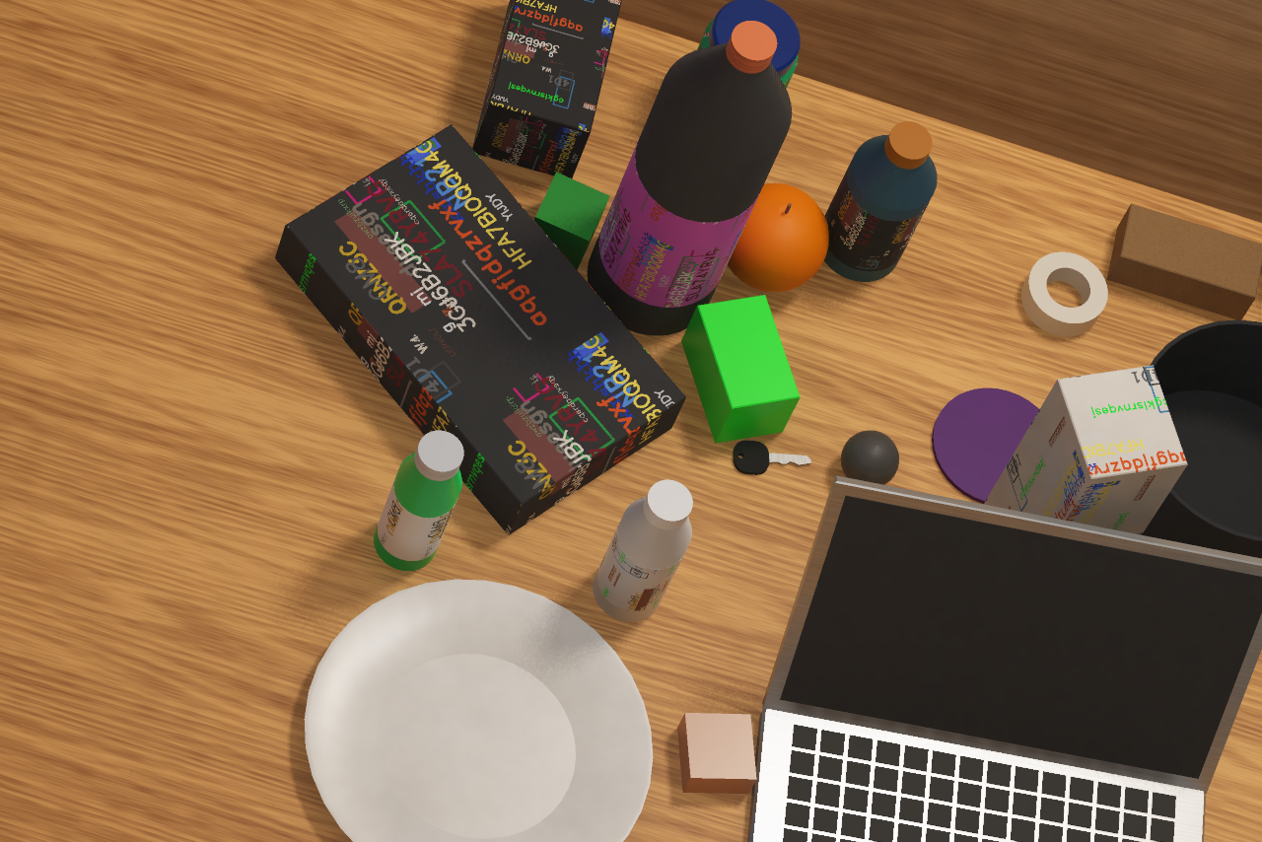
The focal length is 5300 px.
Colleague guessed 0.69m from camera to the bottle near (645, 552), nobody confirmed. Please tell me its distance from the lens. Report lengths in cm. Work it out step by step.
Physical size ≈ 4.6 cm
Opposite edges: (615, 534), (677, 565)
Apparent size = sqrt((677 - 615)^2 + (565 - 534)^2) = 69 px
Distance = focal length * physical size / apparent size = 5300 * 4.6 / 69 = 353.3 cm
